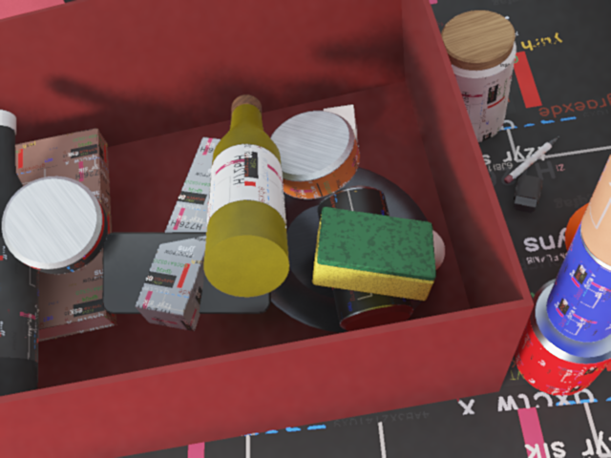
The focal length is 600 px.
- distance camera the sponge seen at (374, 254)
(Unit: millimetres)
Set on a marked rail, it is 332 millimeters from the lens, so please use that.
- 332 millimeters.
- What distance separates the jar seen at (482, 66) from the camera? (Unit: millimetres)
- 434 millimeters.
